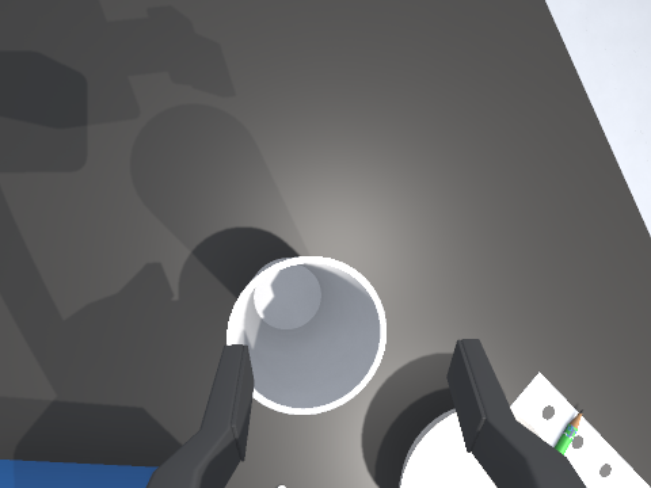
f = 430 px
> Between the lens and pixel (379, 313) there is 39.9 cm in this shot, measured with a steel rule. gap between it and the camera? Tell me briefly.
Depth: 39.9 cm.
